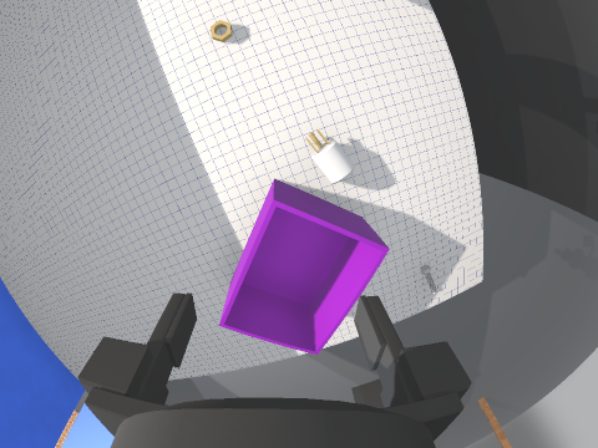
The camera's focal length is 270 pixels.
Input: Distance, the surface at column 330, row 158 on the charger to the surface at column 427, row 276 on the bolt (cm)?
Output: ~20.3 cm
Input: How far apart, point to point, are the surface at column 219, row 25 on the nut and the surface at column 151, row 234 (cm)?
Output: ~23.7 cm
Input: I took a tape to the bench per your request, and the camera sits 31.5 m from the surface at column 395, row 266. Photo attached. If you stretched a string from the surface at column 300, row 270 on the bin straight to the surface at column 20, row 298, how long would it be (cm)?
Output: ~53.3 cm
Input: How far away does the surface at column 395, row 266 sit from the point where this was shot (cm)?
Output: It looks closer to 31.5 cm, so I'd double-check that 31.5 m.
